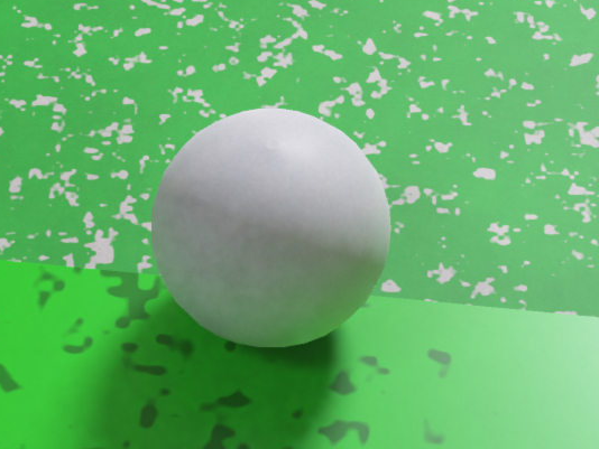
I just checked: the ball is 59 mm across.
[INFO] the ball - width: 59 mm
